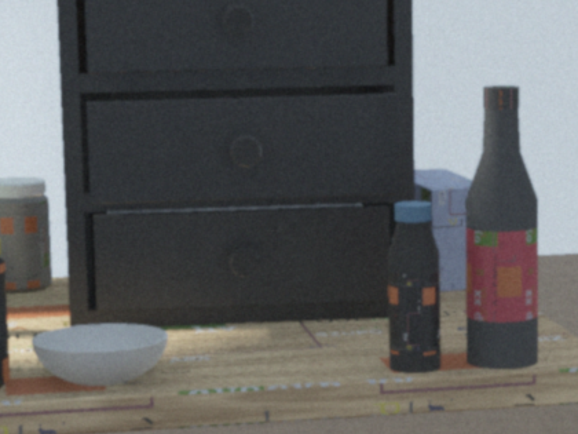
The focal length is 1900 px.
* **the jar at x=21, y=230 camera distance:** 1.94 m
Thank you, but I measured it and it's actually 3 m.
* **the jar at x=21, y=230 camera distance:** 3 m
